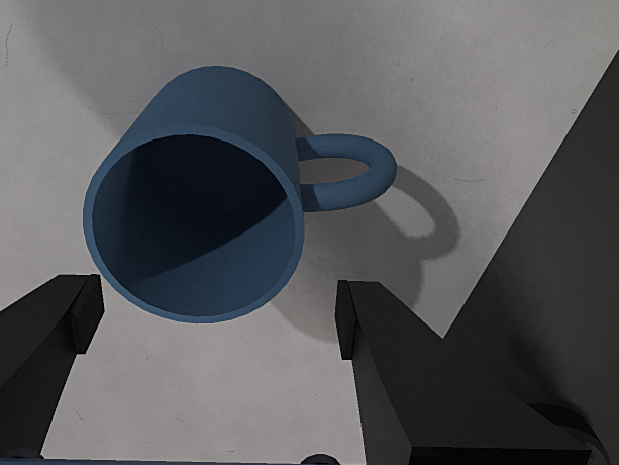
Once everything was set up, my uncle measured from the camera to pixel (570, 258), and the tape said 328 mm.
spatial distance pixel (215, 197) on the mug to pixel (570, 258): 199 mm
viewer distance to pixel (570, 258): 328 mm
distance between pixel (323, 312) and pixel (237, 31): 164 mm
